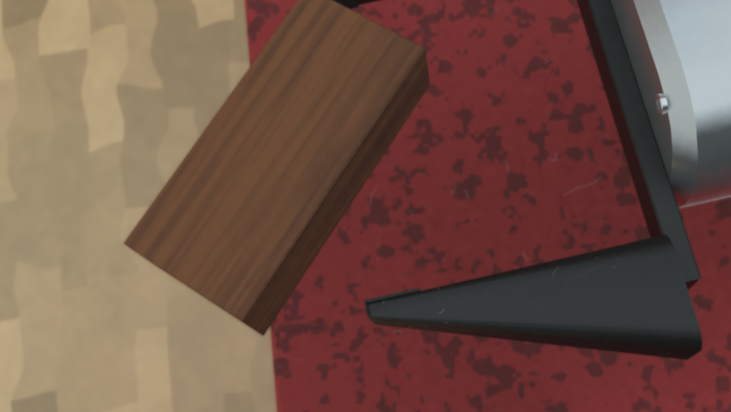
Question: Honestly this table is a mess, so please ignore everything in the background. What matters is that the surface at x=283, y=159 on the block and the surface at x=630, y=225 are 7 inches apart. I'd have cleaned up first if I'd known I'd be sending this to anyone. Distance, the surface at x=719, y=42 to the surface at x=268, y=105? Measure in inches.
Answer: around 4.5 inches

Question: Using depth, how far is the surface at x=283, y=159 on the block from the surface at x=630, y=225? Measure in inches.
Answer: 7 inches

